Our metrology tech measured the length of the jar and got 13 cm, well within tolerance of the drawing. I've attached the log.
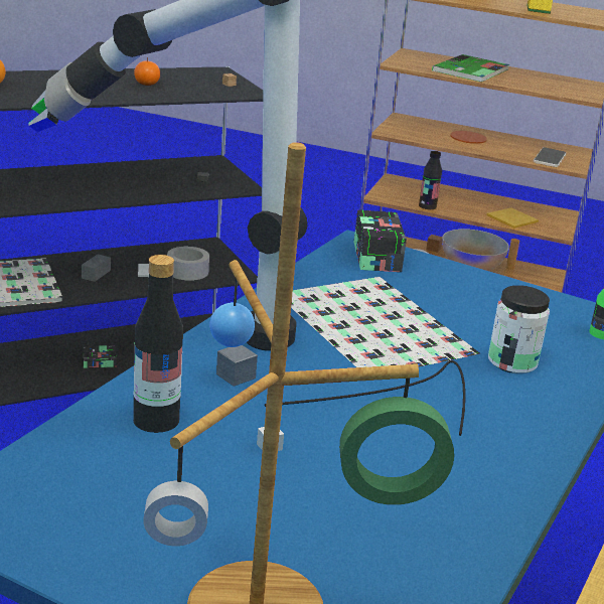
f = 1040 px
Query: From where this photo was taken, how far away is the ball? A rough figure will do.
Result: 95 cm
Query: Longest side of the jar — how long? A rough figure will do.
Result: 13 cm
